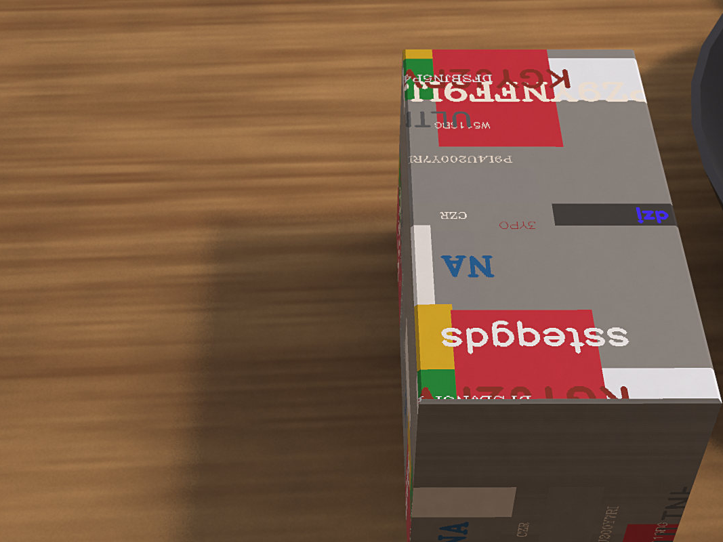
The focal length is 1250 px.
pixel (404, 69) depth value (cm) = 36.1
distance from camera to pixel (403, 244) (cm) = 36.2
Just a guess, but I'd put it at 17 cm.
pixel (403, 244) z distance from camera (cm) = 36.2
